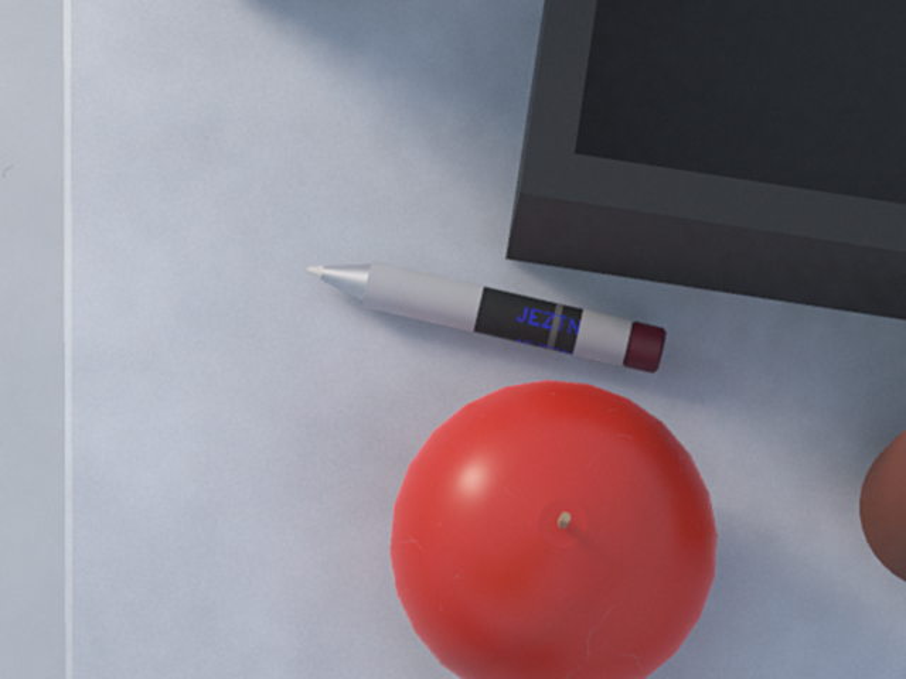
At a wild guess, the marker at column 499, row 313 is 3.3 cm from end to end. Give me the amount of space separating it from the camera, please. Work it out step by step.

Real size ≈ 9.6 cm
Endpoints: (307, 269), (662, 351)
Size in the image = √((662 − 307)² + (351 − 269)²) = 364 px
Focal length ≈ 3180 px
Depth = focal length × real size / size in the image = 3180 × 9.6 / 364 = 83.9 cm
